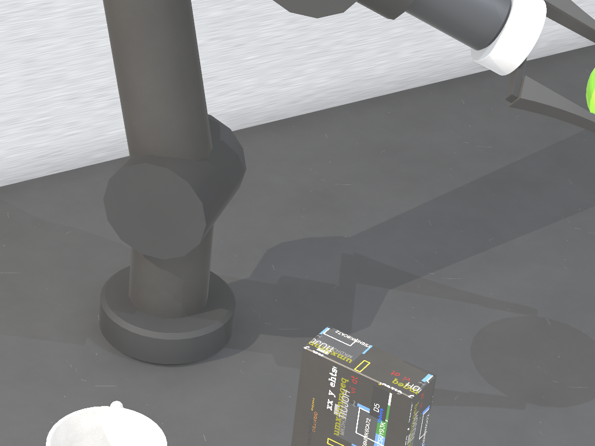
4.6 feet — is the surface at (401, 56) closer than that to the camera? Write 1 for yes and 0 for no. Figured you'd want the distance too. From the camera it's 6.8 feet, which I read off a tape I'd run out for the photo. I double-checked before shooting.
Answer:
0
